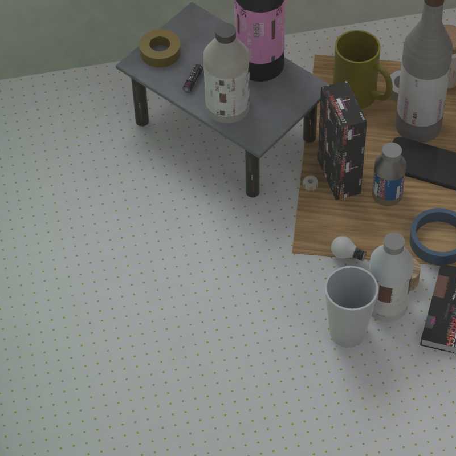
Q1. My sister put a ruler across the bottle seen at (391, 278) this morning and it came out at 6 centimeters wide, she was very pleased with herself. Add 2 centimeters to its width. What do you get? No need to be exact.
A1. 8 centimeters

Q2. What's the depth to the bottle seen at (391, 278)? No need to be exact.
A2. approximately 234 centimeters

